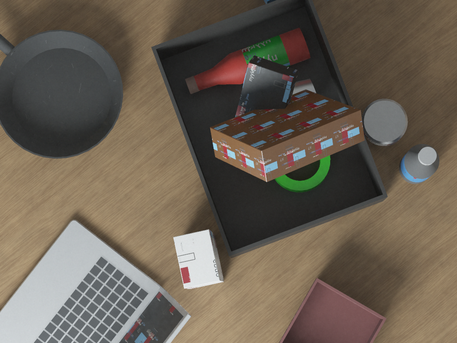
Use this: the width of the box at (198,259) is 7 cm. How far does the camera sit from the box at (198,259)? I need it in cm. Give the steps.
True size ≈ 7.0 cm (given)
Edges: (179, 263), (218, 255)
Size in pixels = √((218 − 179)² + (263 − 255)²) = 40 px
Focal length ≈ 1410 px
Depth = focal length × true size / size in pixels = 1410 × 7.0 / 40 = 246.8 cm
